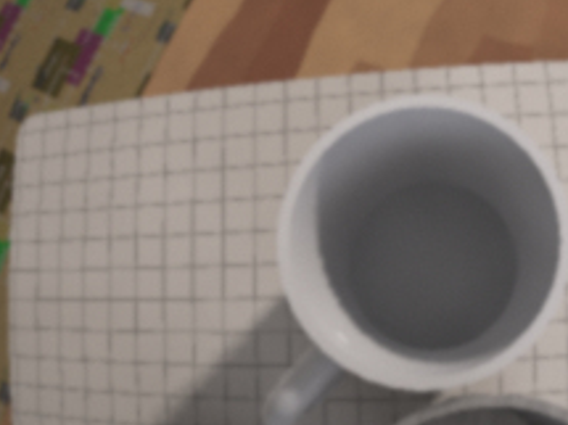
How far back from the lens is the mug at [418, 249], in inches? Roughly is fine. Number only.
9
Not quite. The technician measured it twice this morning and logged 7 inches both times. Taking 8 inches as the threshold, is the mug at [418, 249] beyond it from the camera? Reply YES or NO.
NO
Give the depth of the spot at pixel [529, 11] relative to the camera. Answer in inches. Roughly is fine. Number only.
7
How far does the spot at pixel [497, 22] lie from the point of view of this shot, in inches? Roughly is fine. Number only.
7
